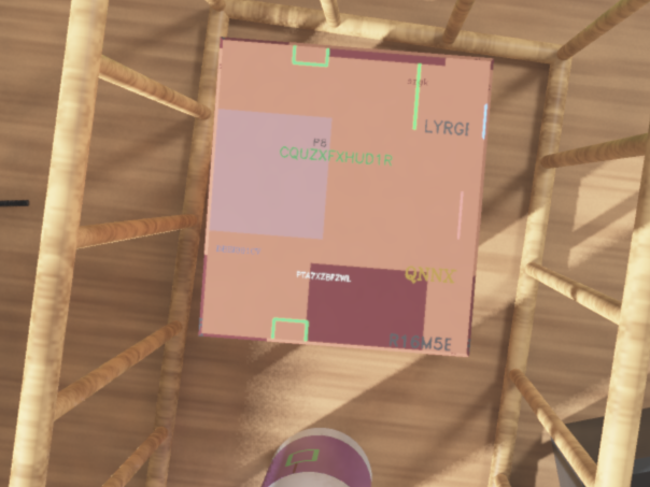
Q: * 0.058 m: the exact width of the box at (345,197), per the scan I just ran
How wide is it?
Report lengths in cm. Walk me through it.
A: Real span = 5.8 cm (from the question)
Answer: 5.8 cm
